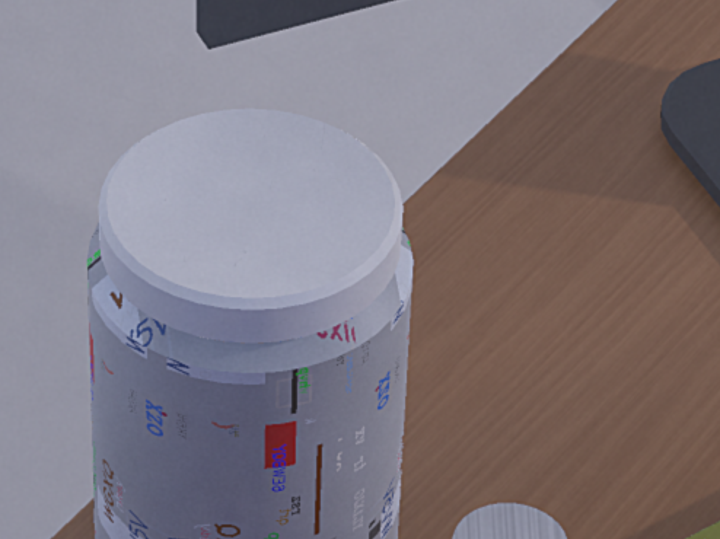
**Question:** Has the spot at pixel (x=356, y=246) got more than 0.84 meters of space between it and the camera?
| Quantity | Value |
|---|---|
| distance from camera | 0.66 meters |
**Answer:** No

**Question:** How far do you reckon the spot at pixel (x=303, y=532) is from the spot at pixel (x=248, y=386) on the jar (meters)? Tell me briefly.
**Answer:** I get 0.04 meters.

